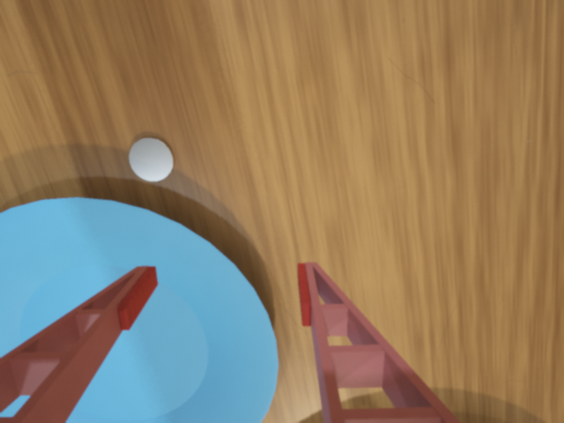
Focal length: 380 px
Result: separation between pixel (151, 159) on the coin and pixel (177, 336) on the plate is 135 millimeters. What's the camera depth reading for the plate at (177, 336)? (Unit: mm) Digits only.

286

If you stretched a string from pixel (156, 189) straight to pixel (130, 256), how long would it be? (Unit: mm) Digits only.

50

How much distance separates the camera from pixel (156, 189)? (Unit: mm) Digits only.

254

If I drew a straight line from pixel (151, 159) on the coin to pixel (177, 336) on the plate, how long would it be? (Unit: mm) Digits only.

135

